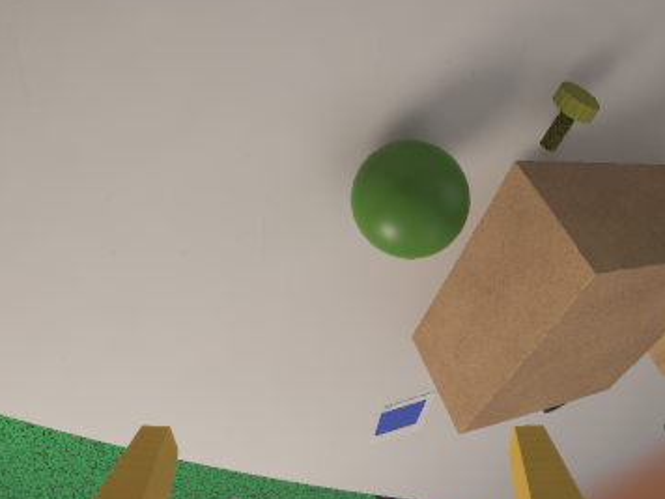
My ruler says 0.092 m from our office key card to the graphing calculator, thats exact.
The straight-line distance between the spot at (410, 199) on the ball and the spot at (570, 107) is 0.106 m.
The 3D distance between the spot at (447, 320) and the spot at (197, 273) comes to 0.179 m.
